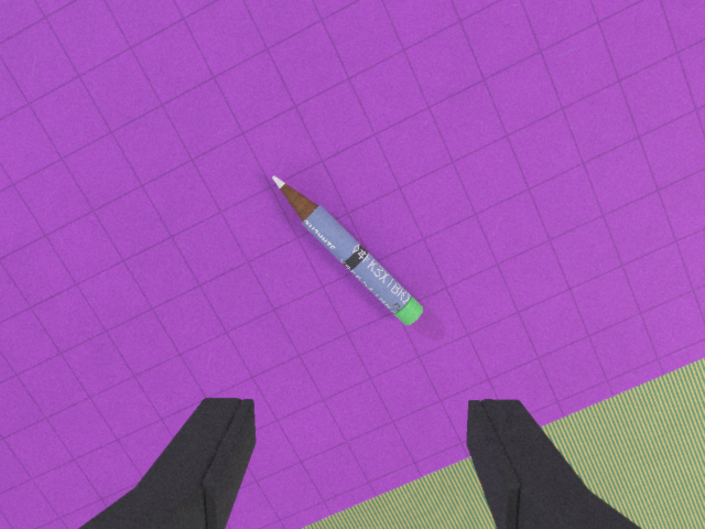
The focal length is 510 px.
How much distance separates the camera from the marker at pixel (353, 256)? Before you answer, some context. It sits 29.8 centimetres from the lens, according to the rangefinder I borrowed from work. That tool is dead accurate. 29.8 centimetres.
